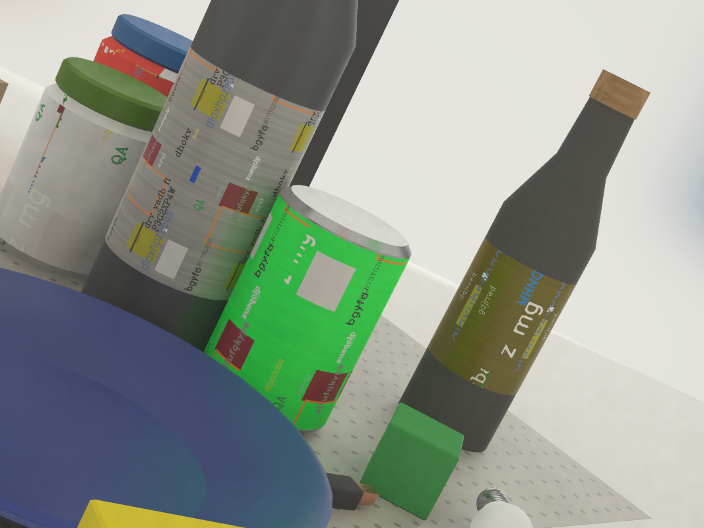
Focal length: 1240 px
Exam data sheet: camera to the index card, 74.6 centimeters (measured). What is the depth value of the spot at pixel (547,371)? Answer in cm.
100.2 centimeters

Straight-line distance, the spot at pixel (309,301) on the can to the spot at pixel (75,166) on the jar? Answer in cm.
15.8 centimeters

